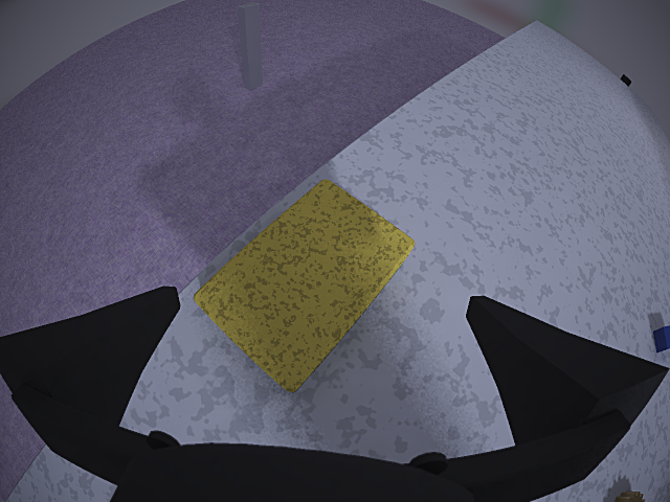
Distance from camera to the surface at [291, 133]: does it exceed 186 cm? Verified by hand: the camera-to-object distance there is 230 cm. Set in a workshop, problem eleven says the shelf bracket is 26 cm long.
Yes

